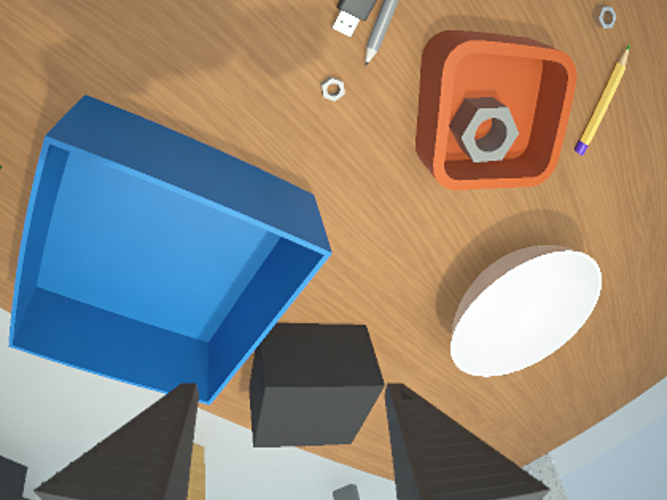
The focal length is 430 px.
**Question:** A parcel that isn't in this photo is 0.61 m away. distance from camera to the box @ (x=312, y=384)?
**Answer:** About 0.319 m.

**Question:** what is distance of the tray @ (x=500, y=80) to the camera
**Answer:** About 0.261 m.

